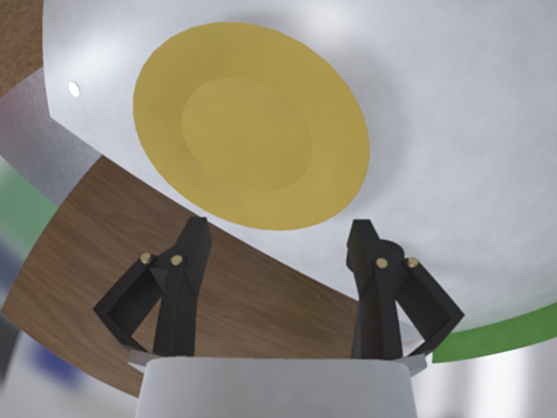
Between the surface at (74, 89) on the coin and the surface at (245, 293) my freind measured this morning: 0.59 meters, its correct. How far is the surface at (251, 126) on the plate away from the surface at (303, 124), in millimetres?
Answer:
44 millimetres
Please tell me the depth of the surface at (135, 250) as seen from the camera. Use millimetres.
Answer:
512 millimetres
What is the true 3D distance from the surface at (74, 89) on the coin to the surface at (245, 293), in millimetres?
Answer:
590 millimetres
